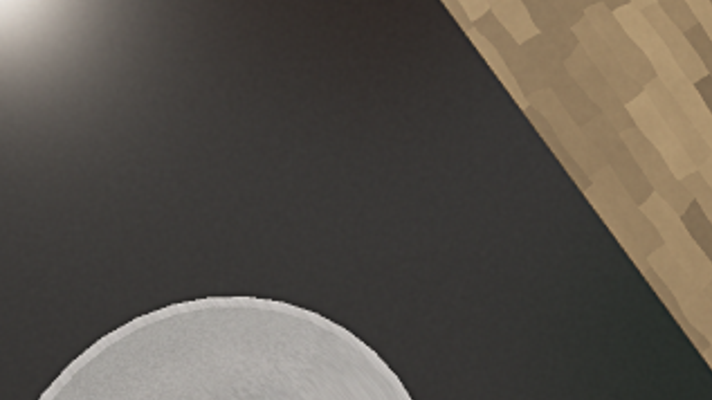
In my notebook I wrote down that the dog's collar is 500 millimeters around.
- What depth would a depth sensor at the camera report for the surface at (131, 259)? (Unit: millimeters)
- approx. 281 millimeters
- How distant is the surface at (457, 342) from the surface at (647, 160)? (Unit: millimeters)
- approx. 1098 millimeters
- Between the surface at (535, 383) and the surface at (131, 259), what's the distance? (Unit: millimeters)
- approx. 159 millimeters
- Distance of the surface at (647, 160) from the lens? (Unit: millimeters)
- approx. 1292 millimeters
